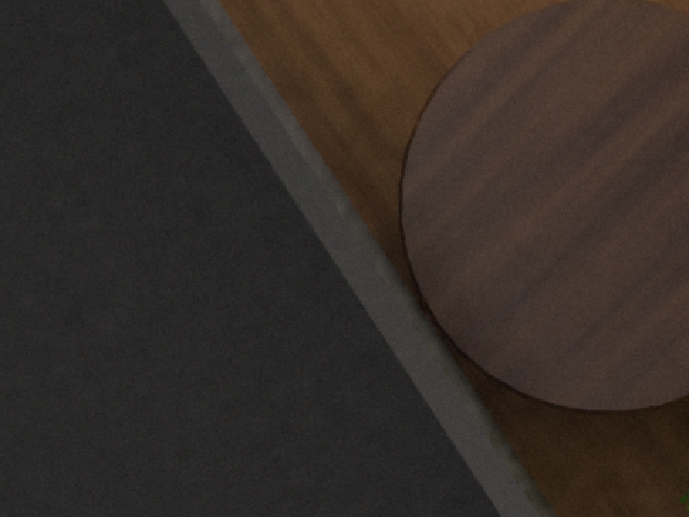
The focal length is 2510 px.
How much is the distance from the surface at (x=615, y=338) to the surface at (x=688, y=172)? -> 2.2 centimetres.
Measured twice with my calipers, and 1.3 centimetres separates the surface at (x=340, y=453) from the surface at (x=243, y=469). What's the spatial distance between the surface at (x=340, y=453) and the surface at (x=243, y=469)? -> 1.3 centimetres.
